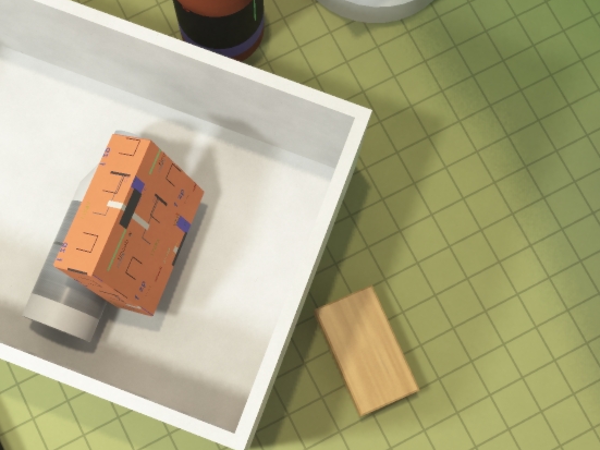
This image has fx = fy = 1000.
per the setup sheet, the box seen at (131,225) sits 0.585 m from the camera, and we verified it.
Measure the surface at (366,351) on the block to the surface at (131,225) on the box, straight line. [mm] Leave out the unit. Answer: 169
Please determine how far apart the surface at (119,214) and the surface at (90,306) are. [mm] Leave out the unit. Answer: 76
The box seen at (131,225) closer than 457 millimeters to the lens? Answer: No.
